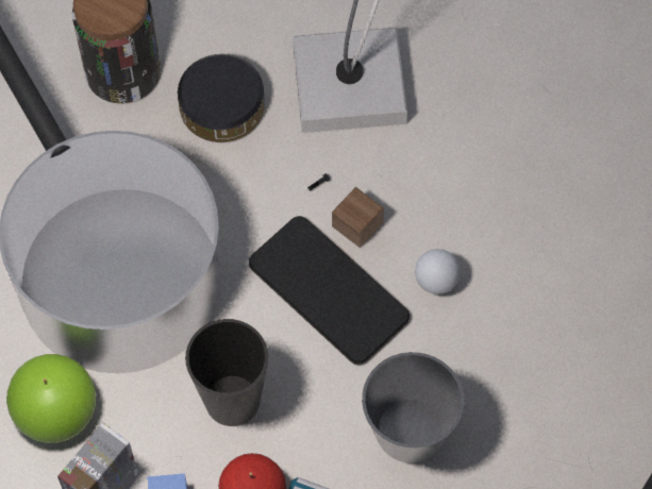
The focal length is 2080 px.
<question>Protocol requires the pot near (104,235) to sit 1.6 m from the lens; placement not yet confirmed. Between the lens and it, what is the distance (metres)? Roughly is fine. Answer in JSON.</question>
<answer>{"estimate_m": 2}</answer>
